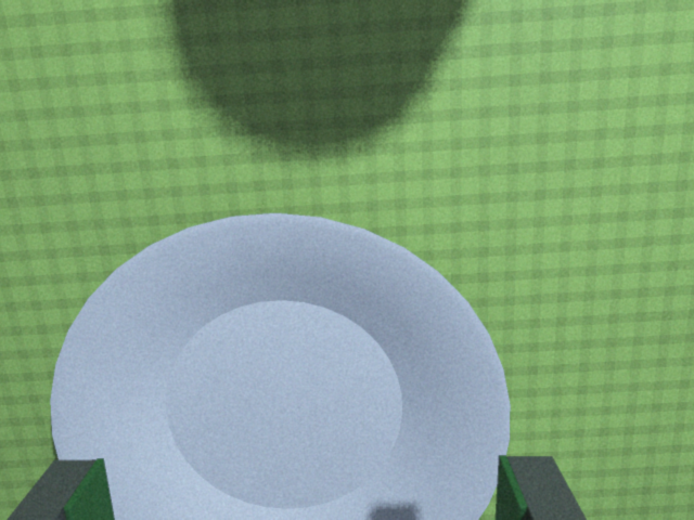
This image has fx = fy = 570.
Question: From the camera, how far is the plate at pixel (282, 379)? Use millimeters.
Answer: 193

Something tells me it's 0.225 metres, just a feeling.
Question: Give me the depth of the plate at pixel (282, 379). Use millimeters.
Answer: 193

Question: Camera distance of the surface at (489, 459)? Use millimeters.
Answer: 187

